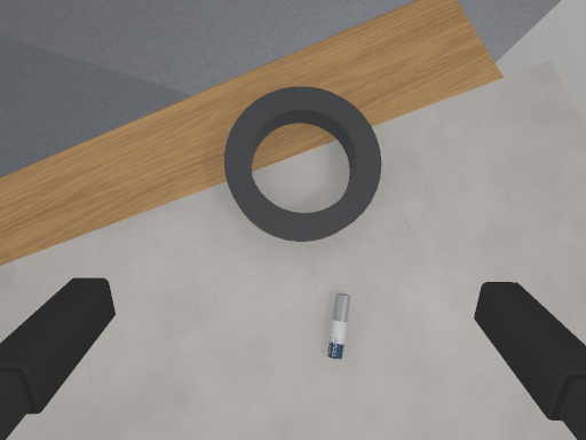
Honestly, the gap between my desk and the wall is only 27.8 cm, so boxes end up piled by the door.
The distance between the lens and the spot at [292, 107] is 25.8 cm.
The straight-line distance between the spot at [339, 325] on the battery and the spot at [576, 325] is 18.3 cm.
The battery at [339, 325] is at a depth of 25 cm.
